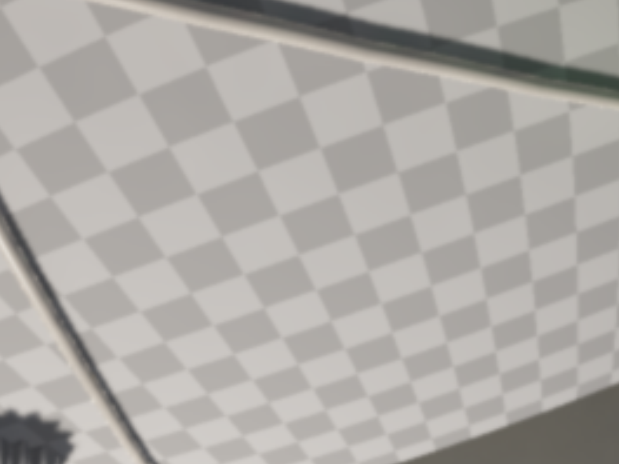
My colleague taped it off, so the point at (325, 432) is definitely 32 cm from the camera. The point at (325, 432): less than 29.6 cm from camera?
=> No
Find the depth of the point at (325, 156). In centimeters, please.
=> Roughly 21.1 cm
